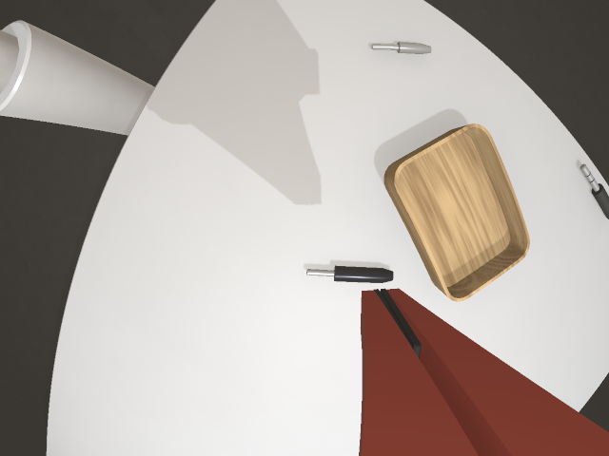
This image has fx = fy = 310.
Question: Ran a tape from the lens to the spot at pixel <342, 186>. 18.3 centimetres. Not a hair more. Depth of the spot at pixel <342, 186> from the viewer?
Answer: 18.3 centimetres

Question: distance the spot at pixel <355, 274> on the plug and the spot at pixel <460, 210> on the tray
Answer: 7.9 centimetres

